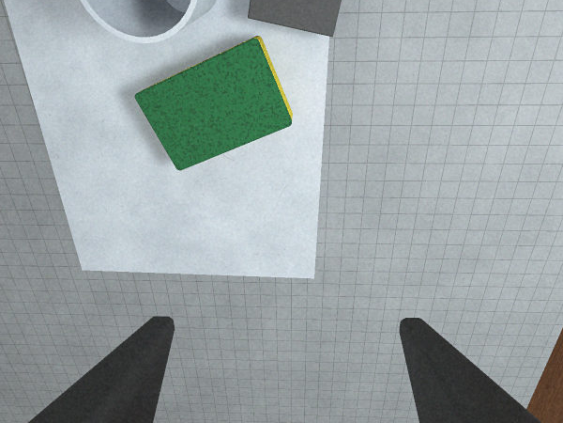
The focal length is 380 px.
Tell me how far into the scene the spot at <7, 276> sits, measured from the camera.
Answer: 44 cm
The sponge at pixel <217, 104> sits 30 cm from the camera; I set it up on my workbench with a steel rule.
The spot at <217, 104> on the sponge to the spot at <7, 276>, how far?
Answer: 33.1 cm
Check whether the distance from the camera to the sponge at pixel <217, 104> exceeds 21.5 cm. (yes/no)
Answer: yes
